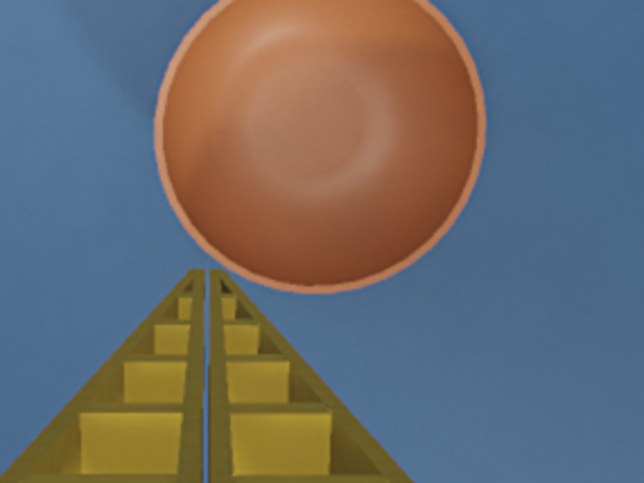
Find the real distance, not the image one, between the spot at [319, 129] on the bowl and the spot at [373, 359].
11.3 centimeters

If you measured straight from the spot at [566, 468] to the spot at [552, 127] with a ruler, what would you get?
16.8 centimeters

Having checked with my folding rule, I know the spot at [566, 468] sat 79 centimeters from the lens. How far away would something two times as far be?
158 centimeters

